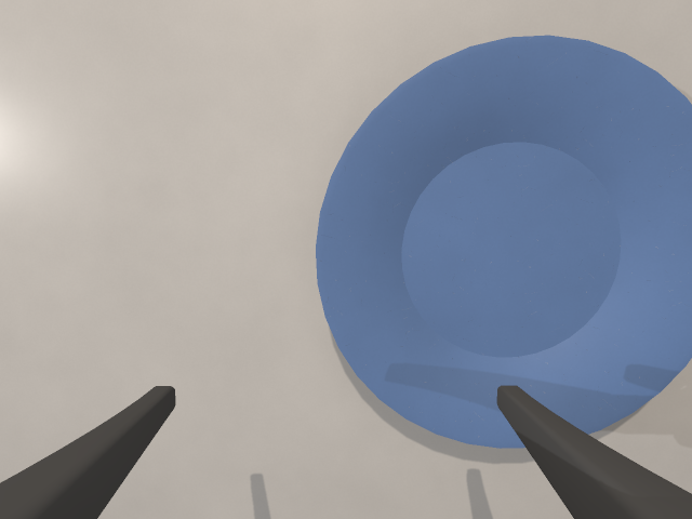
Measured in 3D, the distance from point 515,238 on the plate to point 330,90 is 4 inches.
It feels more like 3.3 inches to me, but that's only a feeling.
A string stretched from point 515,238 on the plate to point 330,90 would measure 4 inches.
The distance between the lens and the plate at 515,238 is 6.6 inches.
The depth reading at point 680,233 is 6.2 inches.
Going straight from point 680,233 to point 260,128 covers 7.1 inches.
